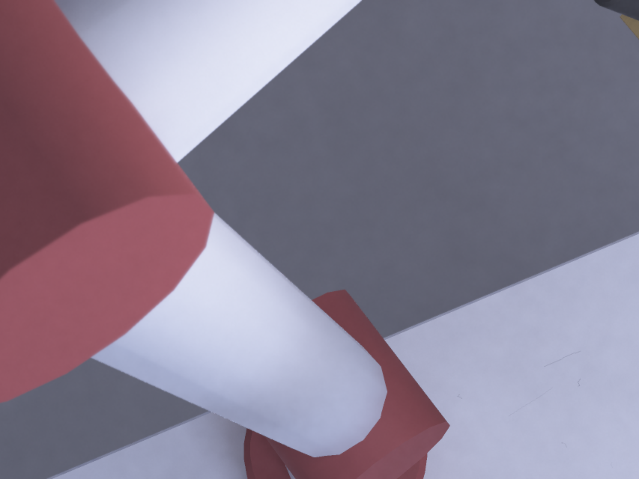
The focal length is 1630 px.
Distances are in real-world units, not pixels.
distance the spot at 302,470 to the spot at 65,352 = 43.5 cm
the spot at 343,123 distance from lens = 195.9 cm
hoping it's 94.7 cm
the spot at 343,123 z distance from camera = 195.9 cm
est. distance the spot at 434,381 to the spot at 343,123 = 97.3 cm
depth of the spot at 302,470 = 84.3 cm
